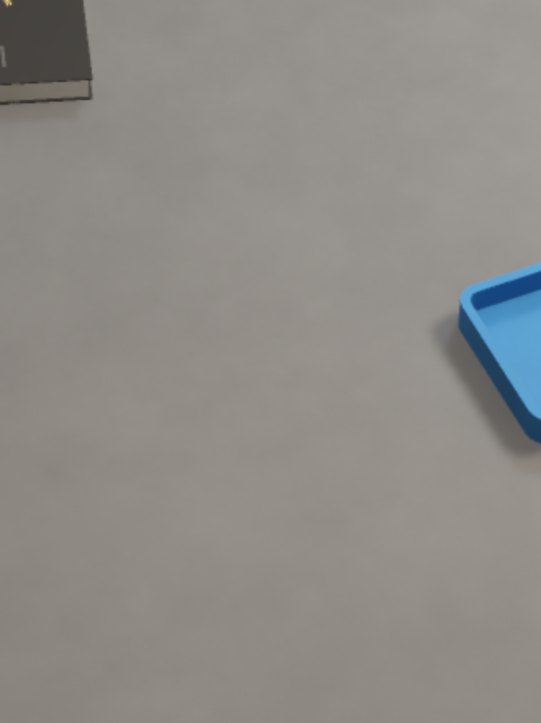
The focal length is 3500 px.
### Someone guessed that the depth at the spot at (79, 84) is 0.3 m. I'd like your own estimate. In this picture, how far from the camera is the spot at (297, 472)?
It's roughly 1.7 m from the lens.

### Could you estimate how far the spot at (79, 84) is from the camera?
The depth is 1.8 m.

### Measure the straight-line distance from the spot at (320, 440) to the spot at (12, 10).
About 0.3 m.

